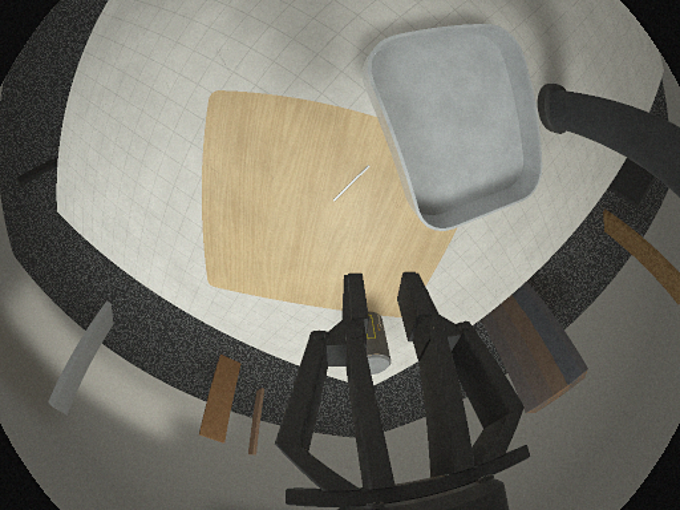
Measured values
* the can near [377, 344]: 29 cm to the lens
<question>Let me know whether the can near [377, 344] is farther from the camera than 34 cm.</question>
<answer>No</answer>
